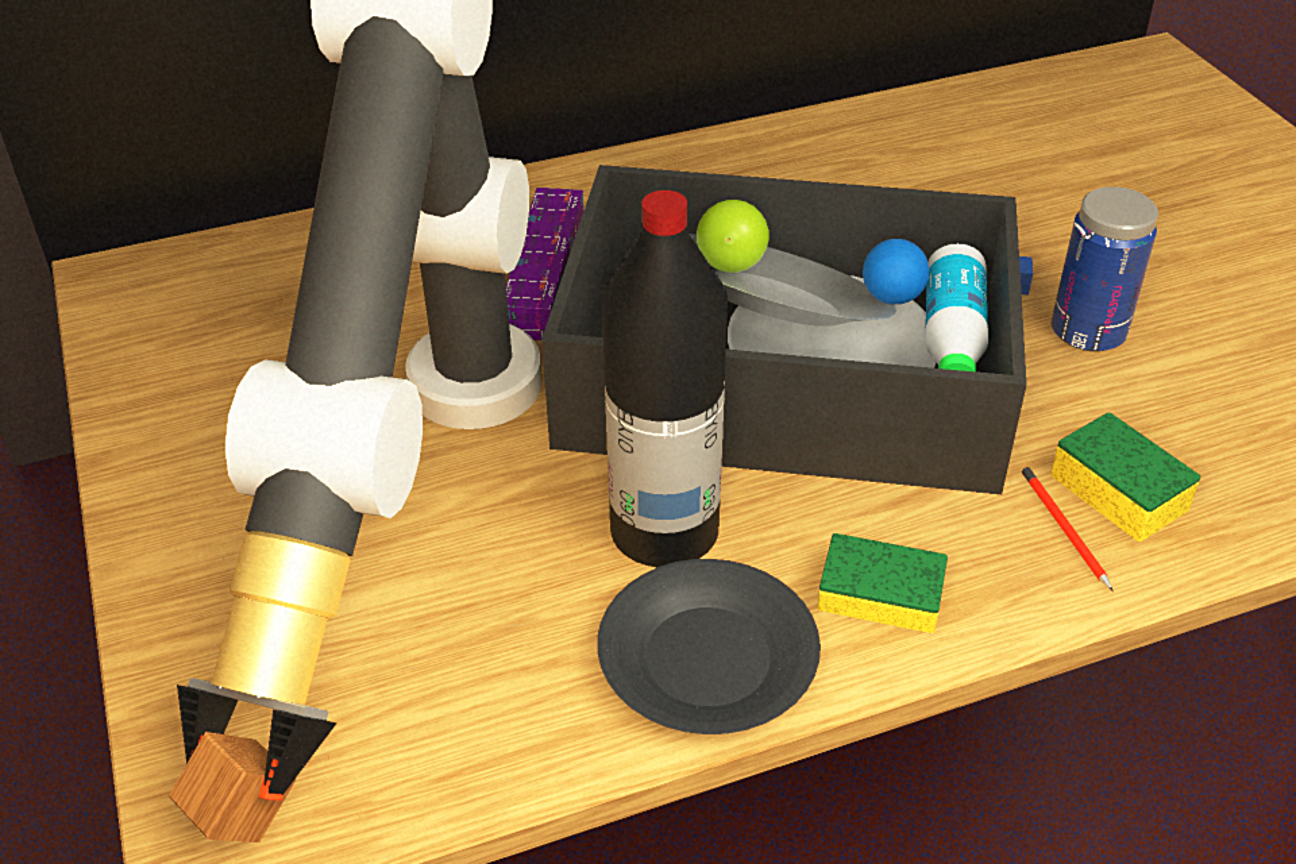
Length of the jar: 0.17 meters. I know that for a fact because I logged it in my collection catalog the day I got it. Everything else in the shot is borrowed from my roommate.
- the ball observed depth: 1.39 meters
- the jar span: 0.17 meters
